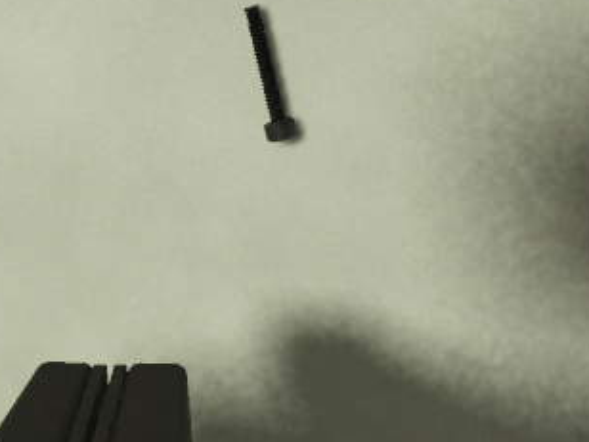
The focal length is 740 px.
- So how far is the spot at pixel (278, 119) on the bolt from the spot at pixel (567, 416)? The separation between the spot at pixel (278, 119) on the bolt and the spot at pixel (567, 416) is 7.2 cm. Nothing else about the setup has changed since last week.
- 7.2 cm.
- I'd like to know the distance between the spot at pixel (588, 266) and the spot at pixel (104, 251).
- 7.9 cm.
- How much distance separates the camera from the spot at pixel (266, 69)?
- 11 cm.
